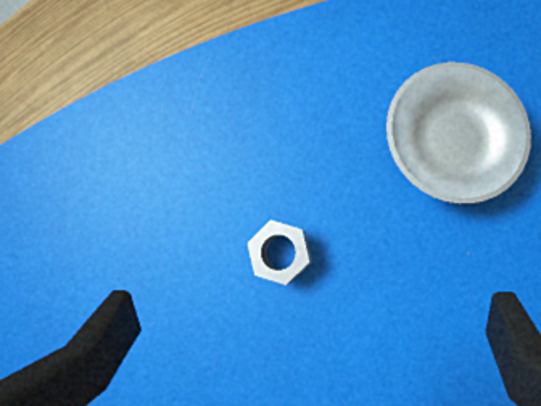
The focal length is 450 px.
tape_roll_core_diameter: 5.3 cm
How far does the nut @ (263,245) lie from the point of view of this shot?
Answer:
25.9 cm
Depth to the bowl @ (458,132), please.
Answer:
25.2 cm
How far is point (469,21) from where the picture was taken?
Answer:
26.3 cm
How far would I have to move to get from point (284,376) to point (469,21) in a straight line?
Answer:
25.6 cm
